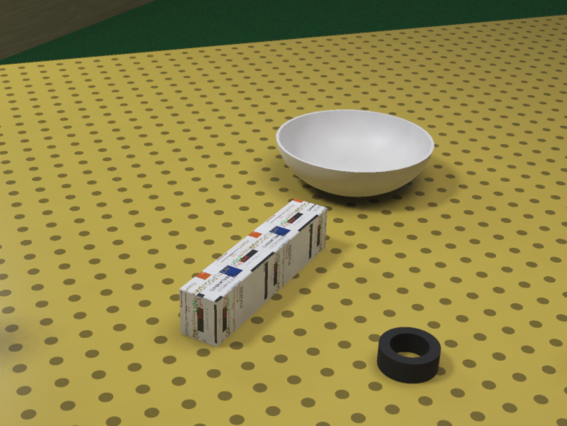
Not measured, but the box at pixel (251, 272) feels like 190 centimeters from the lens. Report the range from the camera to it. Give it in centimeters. 73 centimeters
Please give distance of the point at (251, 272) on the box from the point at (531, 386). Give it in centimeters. 24 centimeters
